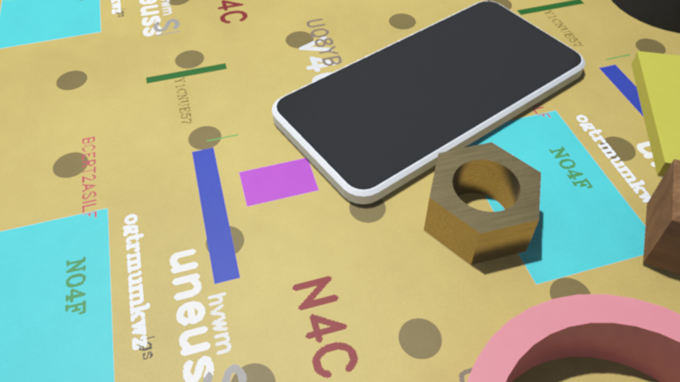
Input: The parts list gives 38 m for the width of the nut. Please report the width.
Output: Roughly 38 millimetres. The 38 m figure must have the wrong number or unit.
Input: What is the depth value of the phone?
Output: Approx. 271 millimetres
